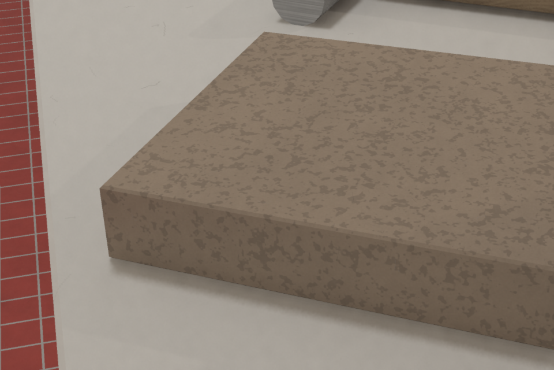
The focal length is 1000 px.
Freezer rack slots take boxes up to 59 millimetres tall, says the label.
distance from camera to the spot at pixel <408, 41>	449 millimetres
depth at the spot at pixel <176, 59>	439 millimetres
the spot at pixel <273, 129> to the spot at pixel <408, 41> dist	148 millimetres
